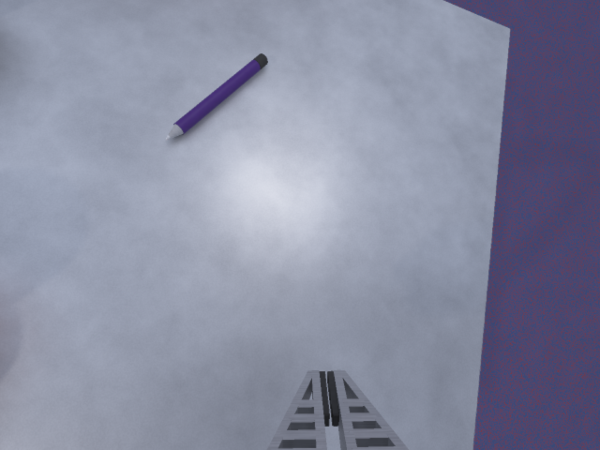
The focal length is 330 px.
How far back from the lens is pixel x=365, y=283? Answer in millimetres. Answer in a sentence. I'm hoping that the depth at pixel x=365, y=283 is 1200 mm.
Measured from the camera, pixel x=365, y=283 is 230 mm away.
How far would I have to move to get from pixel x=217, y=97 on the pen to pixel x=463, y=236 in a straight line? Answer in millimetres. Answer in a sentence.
The distance from pixel x=217, y=97 on the pen to pixel x=463, y=236 is 218 mm.
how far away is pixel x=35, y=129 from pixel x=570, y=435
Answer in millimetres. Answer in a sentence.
Going straight from pixel x=570, y=435 to pixel x=35, y=129 covers 1464 mm.
